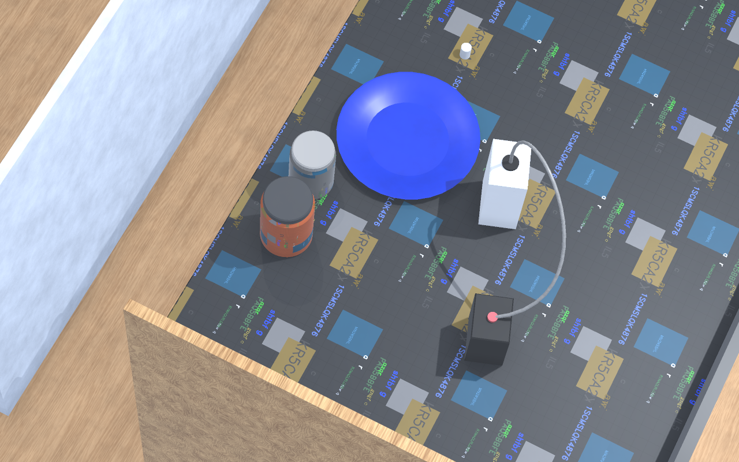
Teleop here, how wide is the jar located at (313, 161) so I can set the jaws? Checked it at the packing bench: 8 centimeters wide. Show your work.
True size ~ 8.0 cm (from the question)
So the width is 8.0 cm.
